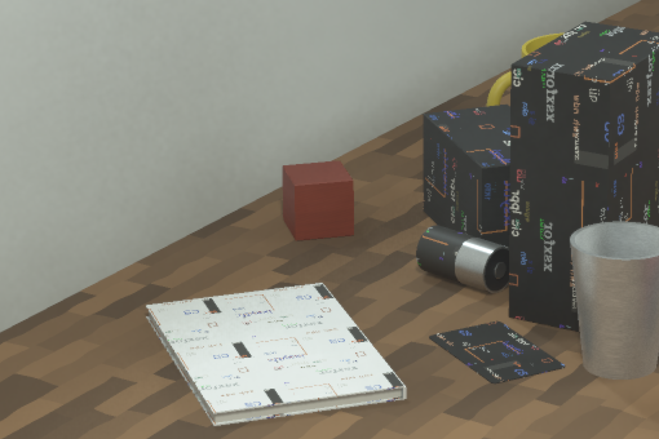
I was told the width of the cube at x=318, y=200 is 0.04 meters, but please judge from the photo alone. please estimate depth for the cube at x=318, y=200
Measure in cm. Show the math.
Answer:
Physical size ≈ 4.9 cm
Endpoints: (283, 203), (352, 197)
Apparent size = √((352 − 283)² + (203 − 197)²) = 69 px
Focal length ≈ 2780 px
Depth = focal length × physical size ÷ apparent size = 2780 × 4.9 ÷ 69 = 197.4 cm
